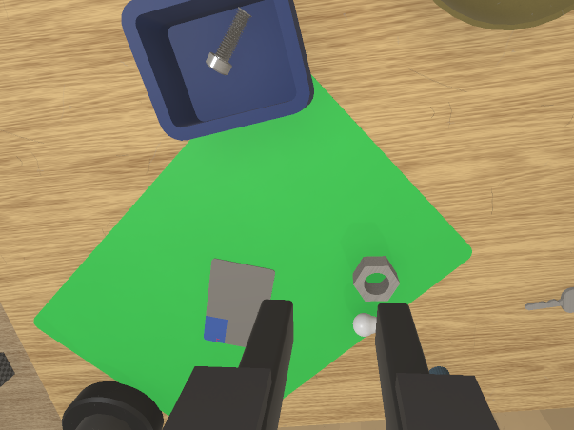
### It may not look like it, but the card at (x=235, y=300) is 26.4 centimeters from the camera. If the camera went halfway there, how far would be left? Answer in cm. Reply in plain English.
That comes to 13.2 centimeters.

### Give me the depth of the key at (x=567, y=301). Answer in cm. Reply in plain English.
Measured from the camera, the key at (x=567, y=301) is 22.7 centimeters away.

